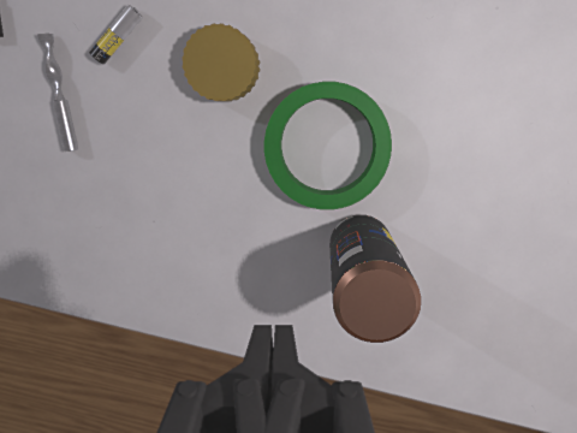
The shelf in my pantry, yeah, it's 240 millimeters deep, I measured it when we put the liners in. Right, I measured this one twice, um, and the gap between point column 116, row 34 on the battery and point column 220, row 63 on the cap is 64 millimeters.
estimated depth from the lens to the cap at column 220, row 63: 257 millimeters
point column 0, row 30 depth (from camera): 277 millimeters
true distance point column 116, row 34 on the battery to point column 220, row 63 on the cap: 64 millimeters
